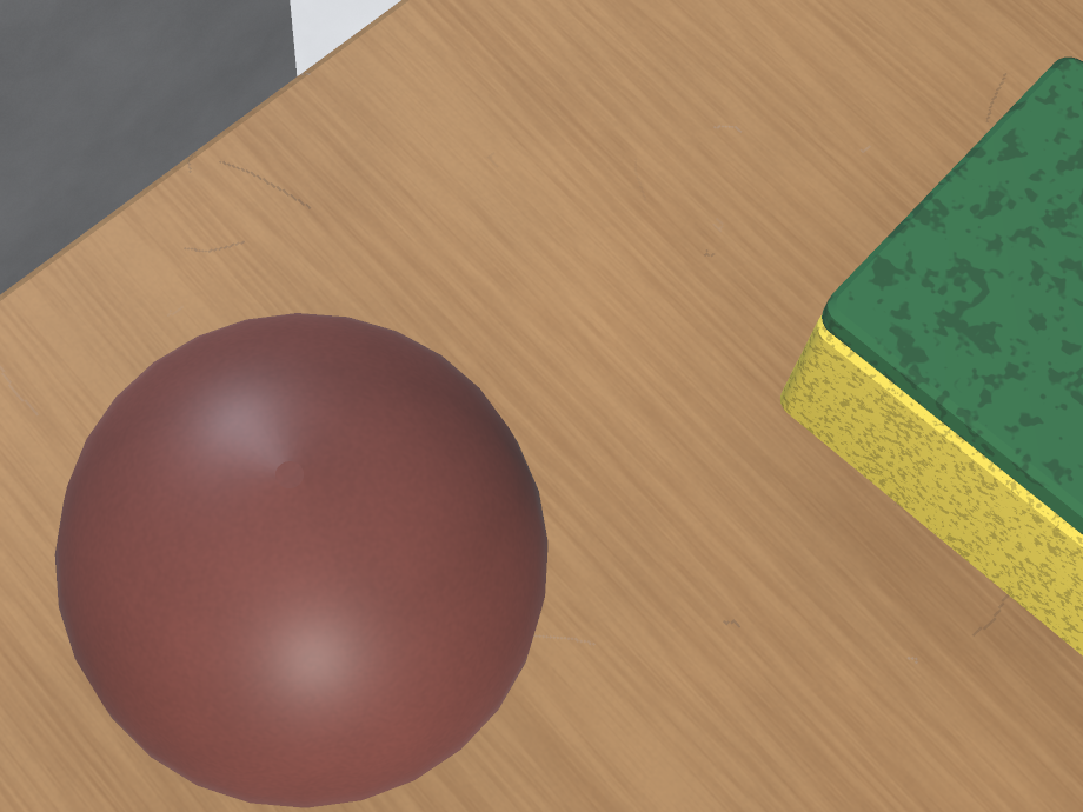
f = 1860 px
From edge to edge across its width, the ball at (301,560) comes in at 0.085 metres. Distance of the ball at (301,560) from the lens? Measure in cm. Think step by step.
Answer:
Actual size = 8.5 cm (from the question)
Edges: (66, 489), (535, 630)
Size in pixels = √((535 − 66)² + (630 − 489)²) = 490 px
Depth = focal length × actual size / size in pixels = 1860 × 8.5 / 490 = 32.3 cm
